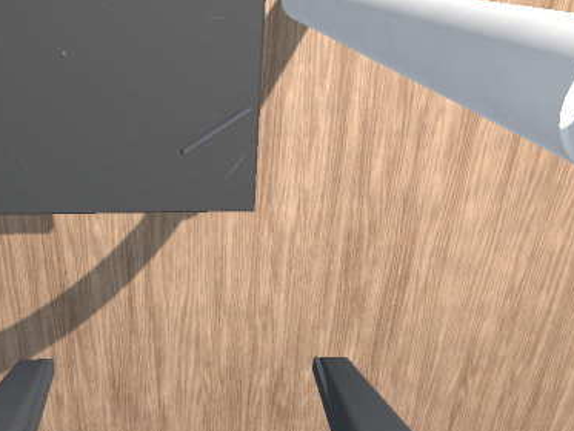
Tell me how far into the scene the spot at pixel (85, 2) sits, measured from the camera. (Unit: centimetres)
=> 29.9 centimeters
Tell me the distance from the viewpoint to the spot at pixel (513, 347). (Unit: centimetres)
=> 174.7 centimeters
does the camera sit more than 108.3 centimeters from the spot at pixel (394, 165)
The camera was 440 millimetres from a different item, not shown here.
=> yes
